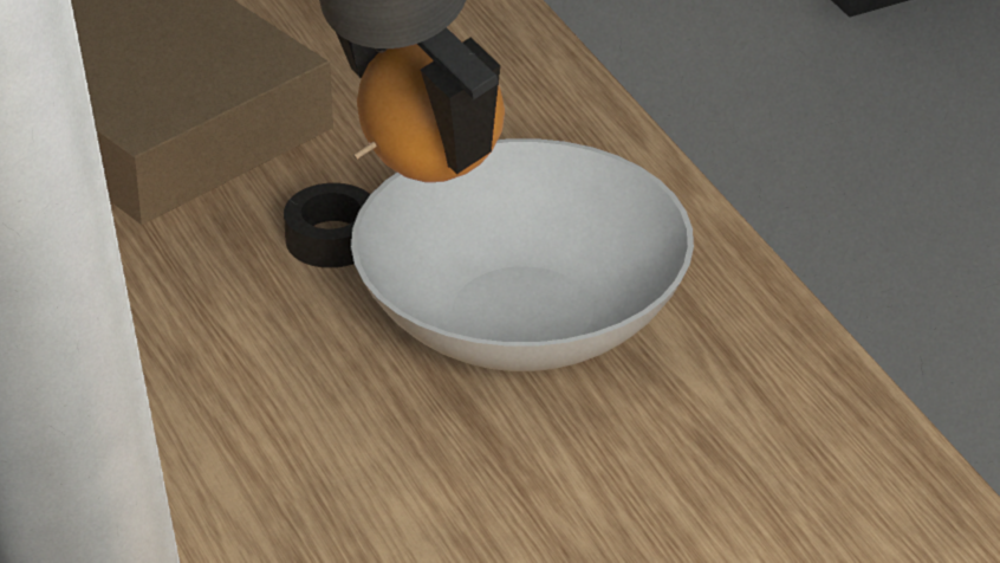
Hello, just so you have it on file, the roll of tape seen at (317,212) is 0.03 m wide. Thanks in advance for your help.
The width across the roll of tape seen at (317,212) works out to 0.03 m.
